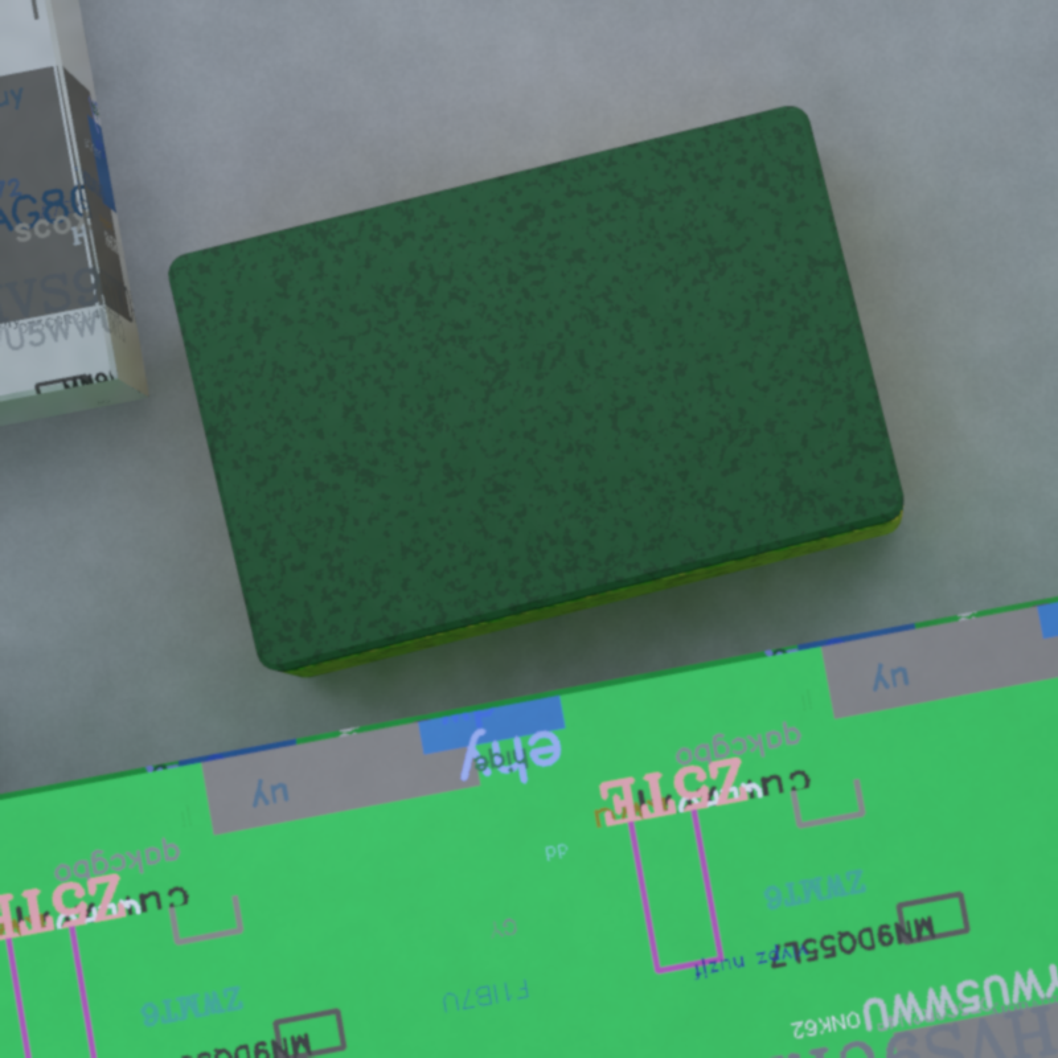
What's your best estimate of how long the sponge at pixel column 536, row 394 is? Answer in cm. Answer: 10.3 cm end to end.
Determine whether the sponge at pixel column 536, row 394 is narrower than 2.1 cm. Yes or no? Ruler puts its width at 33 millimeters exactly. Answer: no
